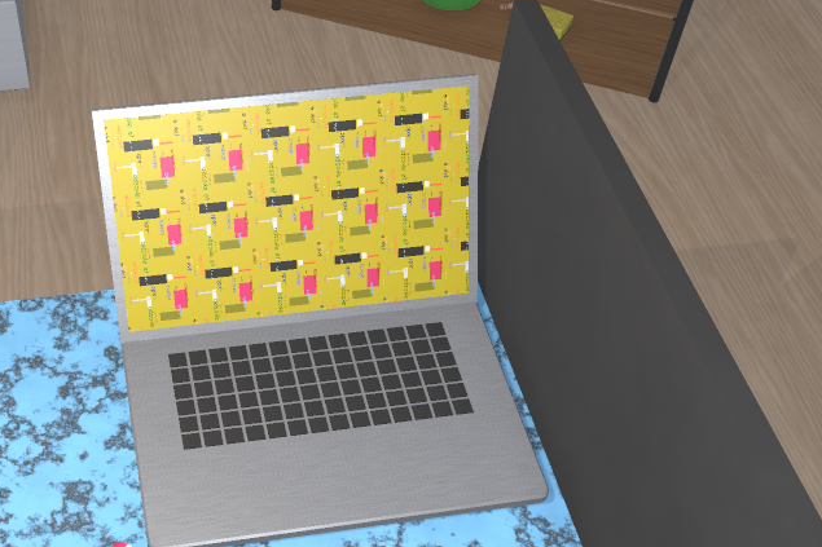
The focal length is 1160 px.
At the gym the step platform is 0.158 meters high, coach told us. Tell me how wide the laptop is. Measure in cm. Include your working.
Distance from the camera ~ 110.5 cm
Opposite edges: (119, 333), (477, 285)
Apparent span = sqrt((477 - 119)**2 + (333 - 285)**2) = 361 px
Actual span = distance from the camera * apparent span / focal length = 110.5 * 361 / 1160 = 34.4 cm
